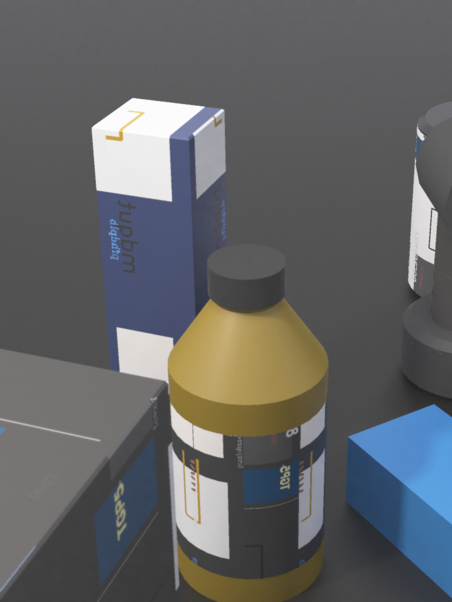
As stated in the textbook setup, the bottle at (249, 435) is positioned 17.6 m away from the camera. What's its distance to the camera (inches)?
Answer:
It looks closer to 17.6 inches, so I'd double-check that 17.6 m.
